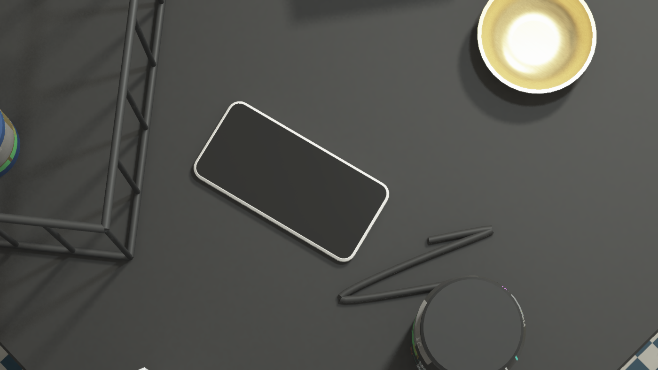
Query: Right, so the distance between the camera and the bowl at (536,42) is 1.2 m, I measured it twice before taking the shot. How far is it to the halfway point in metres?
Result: 0.6 m
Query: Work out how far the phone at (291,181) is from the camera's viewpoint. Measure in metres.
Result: about 1.2 m
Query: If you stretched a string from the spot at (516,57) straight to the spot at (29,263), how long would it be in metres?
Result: about 0.3 m
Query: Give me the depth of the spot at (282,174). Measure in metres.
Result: about 1.2 m
